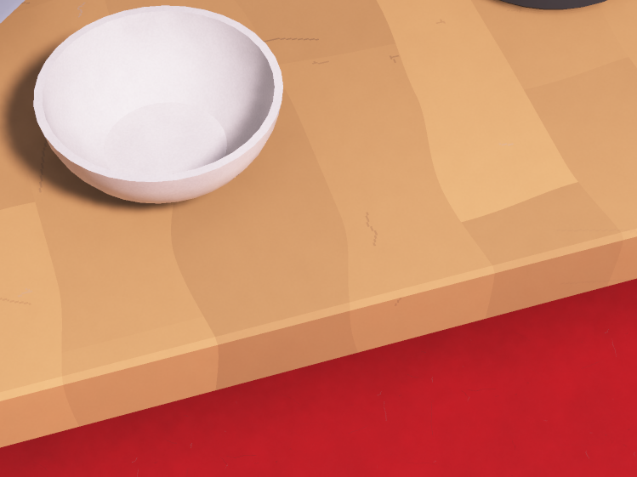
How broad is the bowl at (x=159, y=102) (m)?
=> About 0.085 metres.
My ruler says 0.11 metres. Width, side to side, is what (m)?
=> 0.11 metres.
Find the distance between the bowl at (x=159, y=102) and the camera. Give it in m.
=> About 0.715 metres.
